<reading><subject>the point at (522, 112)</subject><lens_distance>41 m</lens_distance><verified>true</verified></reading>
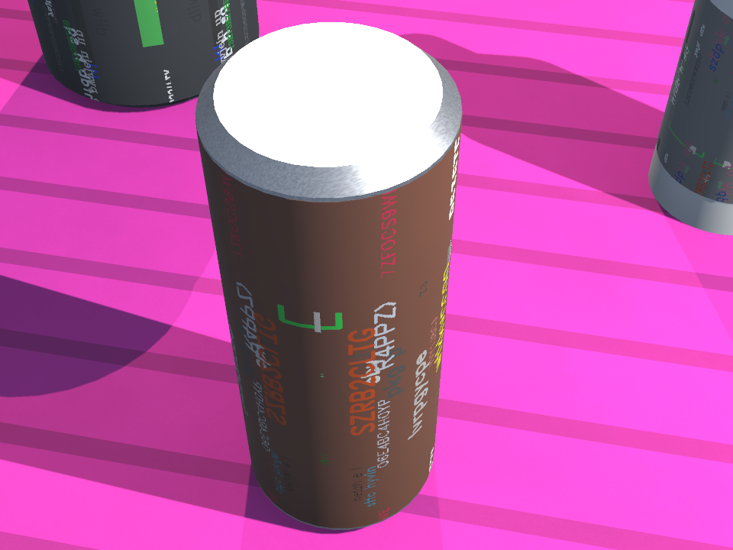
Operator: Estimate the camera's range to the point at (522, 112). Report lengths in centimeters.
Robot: I think there's been a mix-up: it looks like 40.6 cm, not 41 m.
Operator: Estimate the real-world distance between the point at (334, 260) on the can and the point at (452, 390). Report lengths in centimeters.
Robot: 12.8 cm
